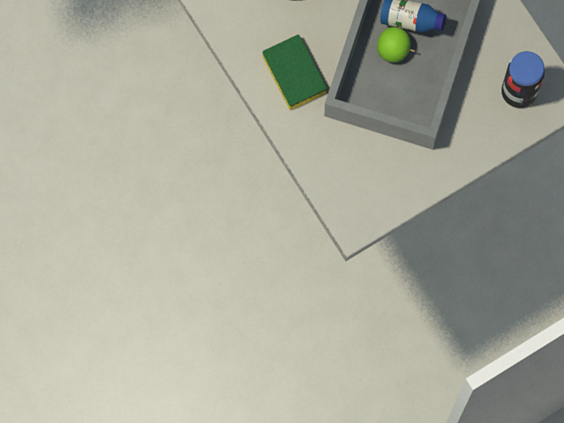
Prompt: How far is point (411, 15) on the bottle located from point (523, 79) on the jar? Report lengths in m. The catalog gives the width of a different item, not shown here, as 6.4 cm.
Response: 0.24 m

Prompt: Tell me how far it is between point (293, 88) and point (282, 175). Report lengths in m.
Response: 0.93 m

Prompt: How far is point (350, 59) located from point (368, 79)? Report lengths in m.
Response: 0.05 m

